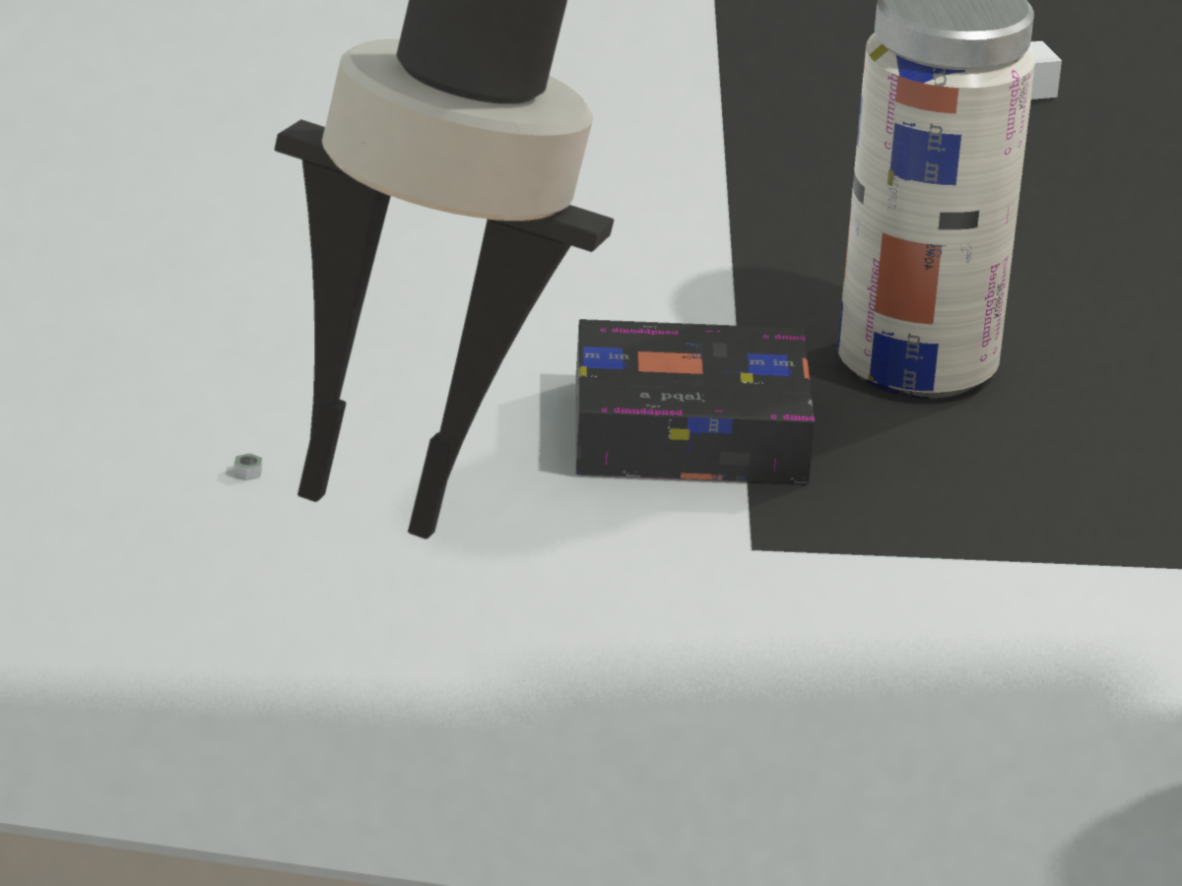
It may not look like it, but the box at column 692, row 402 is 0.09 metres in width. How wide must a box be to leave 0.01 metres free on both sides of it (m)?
0.11 metres.
